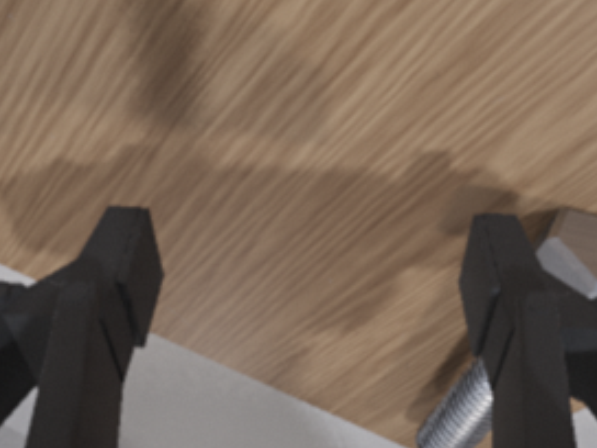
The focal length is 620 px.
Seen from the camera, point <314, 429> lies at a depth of 11.3 inches.
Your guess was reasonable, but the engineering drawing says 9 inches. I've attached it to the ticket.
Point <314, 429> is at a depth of 9 inches.
